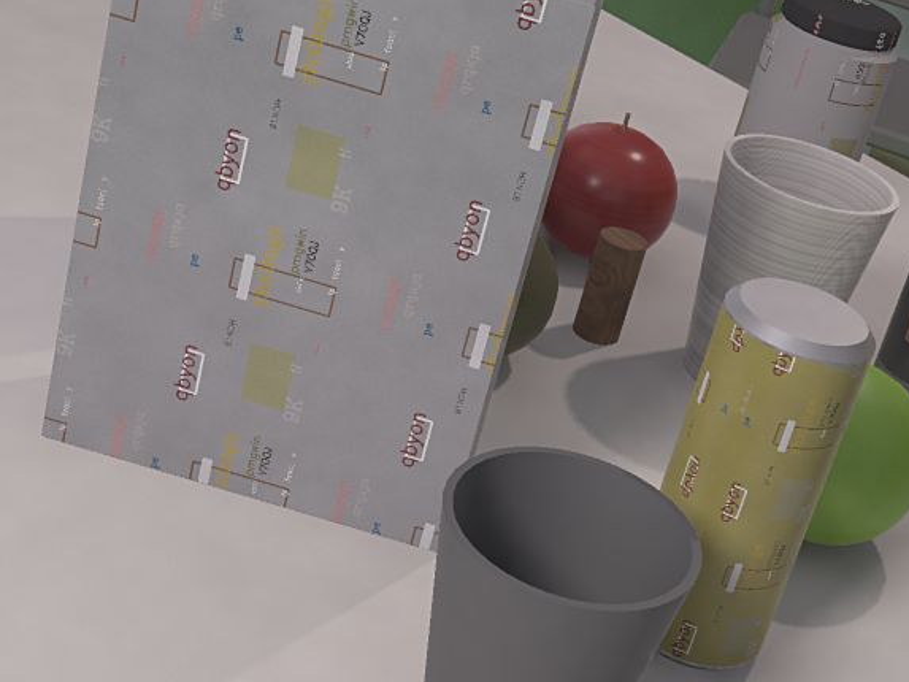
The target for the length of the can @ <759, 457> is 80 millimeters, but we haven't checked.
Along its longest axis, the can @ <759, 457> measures 139 millimeters.
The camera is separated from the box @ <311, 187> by 537 millimeters.
